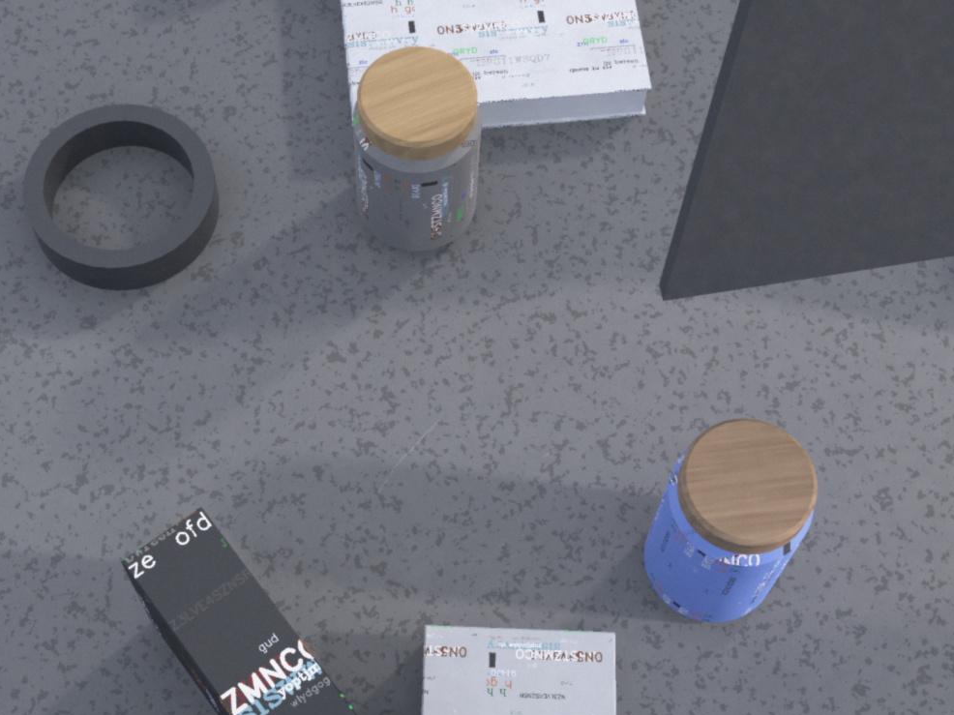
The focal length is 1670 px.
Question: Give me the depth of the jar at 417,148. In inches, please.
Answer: 30.1 inches.

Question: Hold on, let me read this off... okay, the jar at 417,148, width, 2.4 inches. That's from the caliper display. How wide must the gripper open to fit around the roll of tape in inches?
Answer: 3.8 inches wide.

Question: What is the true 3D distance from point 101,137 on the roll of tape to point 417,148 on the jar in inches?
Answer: I get 8 inches.

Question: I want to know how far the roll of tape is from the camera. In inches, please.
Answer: The camera is 35.3 inches from the roll of tape.

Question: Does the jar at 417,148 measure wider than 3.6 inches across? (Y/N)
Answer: N.

